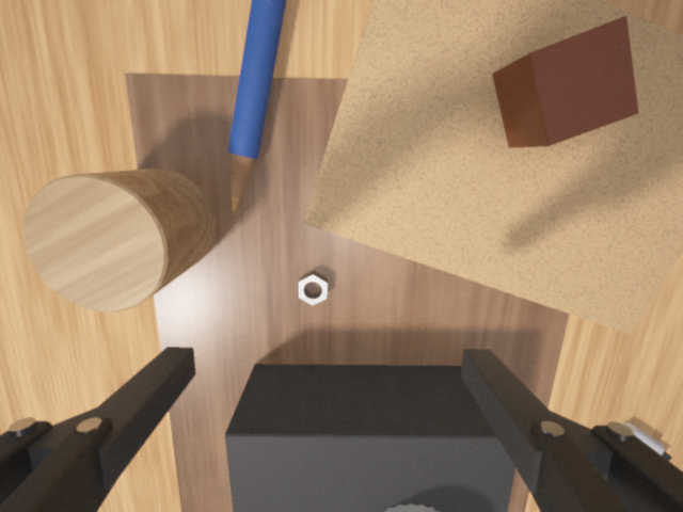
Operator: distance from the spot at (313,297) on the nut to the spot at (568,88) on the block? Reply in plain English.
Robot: Roughly 5.9 inches in a straight line.
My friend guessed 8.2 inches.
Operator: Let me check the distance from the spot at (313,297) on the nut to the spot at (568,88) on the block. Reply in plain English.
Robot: My estimate is 5.9 inches.
